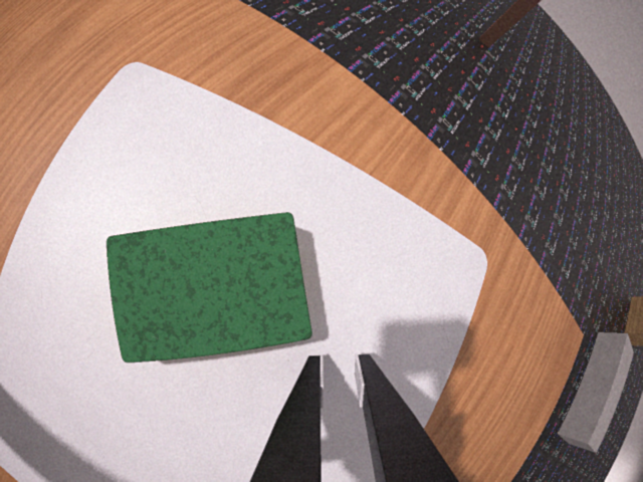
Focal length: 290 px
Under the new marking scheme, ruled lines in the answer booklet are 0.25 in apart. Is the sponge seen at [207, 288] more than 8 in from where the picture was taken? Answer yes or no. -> No.
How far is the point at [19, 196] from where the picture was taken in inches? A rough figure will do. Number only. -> 5
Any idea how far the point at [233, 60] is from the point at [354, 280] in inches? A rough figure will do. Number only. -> 7
